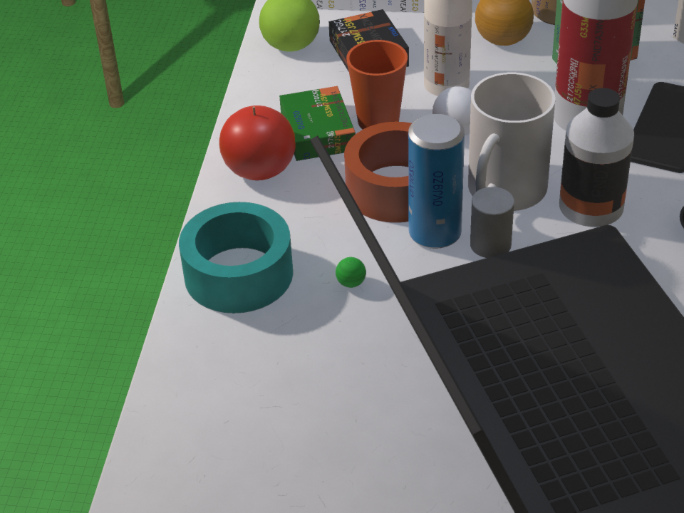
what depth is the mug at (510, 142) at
1.35 m.
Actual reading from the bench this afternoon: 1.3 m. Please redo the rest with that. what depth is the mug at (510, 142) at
It's 1.3 m.
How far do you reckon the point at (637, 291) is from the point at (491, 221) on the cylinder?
I get 0.15 m.
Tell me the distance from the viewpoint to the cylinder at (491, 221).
That's 1.28 m.
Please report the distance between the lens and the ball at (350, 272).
1.27 m.
